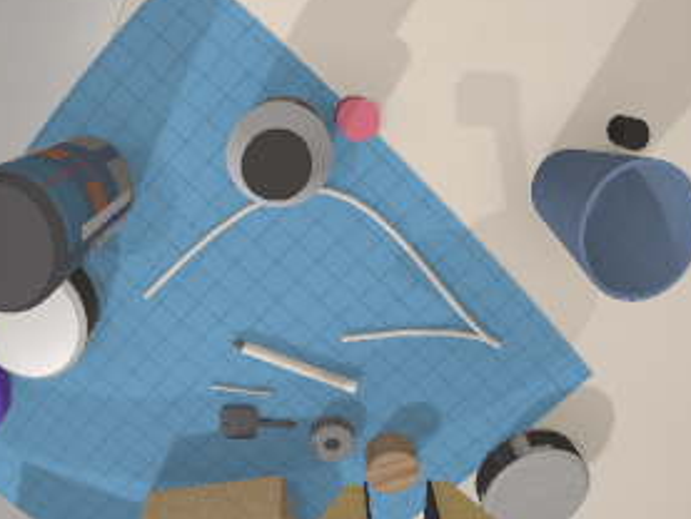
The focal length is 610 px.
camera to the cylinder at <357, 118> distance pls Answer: Around 12.6 in.
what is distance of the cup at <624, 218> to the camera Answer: Close to 13.5 in.
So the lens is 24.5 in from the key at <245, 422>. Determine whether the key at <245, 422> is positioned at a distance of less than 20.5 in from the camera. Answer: Nope.
